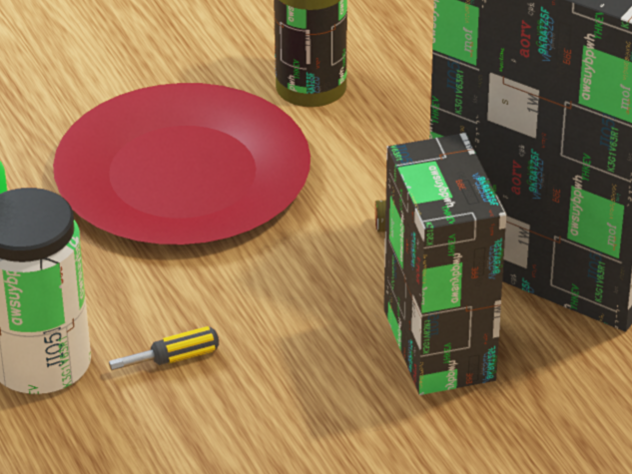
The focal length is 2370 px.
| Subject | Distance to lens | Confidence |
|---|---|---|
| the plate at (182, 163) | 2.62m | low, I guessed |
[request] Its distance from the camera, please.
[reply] 1.99m.
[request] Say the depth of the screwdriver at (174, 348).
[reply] 1.8m.
